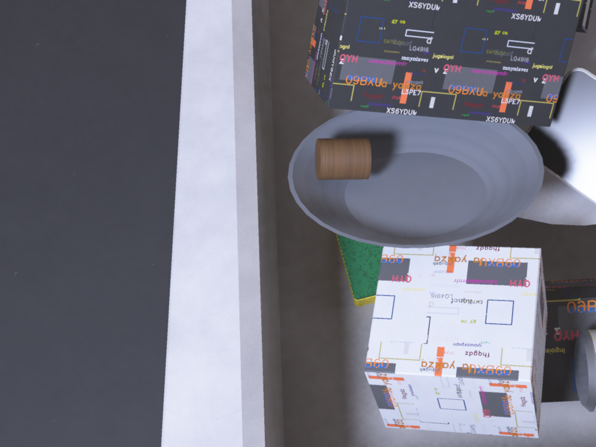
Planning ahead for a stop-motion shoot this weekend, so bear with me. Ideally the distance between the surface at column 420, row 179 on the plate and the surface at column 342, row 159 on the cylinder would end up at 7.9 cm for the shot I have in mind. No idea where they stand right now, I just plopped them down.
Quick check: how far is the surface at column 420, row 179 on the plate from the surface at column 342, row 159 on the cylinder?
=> approx. 6.2 cm
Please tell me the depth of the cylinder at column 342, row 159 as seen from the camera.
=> approx. 82.8 cm
